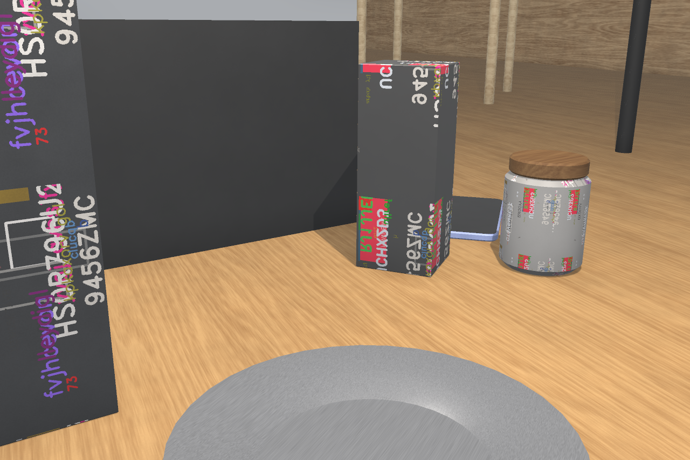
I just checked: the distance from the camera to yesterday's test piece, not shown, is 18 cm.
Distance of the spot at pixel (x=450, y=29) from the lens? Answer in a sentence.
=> The distance from the camera to the spot at pixel (x=450, y=29) is 448.6 cm.
